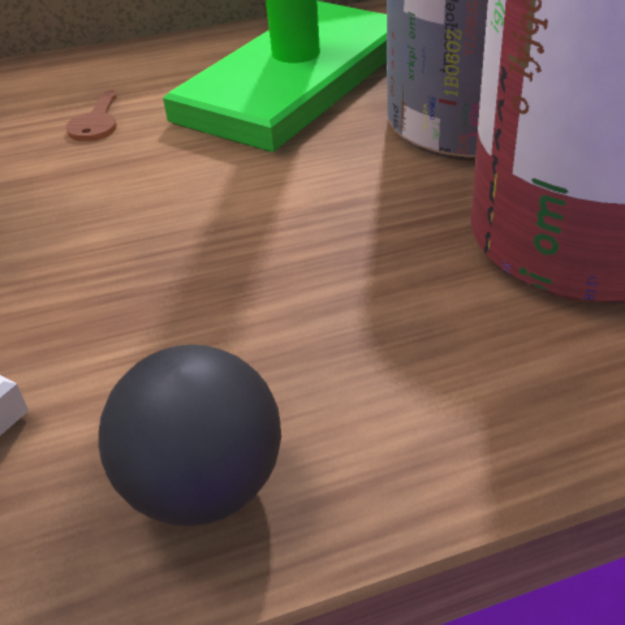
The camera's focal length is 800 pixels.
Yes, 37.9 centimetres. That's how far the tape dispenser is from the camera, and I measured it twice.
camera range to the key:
35.1 centimetres
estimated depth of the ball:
17.3 centimetres
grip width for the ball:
4.1 centimetres
